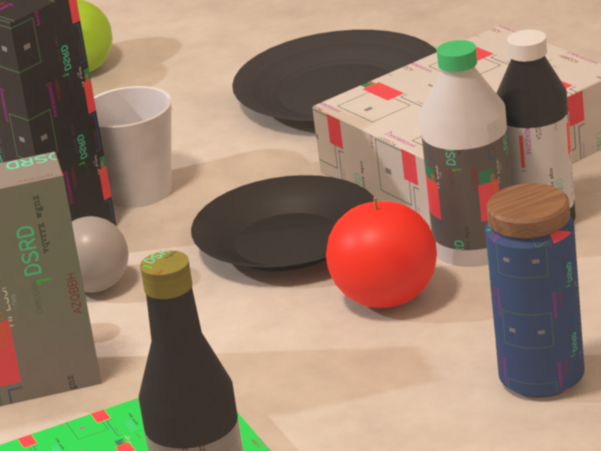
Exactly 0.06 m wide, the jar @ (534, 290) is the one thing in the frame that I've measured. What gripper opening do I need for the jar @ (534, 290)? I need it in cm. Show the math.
Actual size ≈ 6.0 cm (given)
So the width is 6.0 cm.
